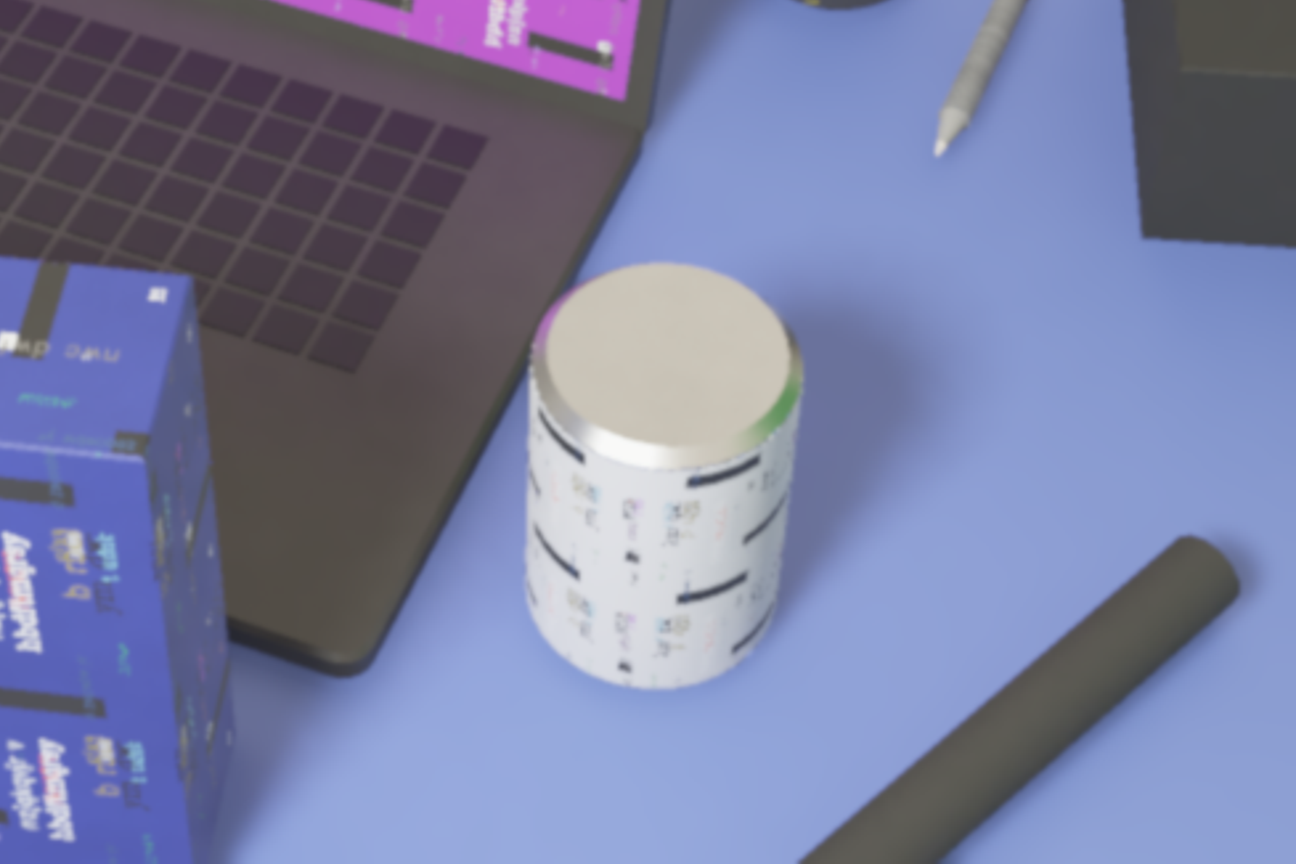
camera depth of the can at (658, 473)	833 mm.
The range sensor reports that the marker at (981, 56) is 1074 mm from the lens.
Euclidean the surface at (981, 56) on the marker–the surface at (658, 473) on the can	299 mm.
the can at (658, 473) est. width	72 mm.
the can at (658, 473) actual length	125 mm.
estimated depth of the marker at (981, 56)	1074 mm.
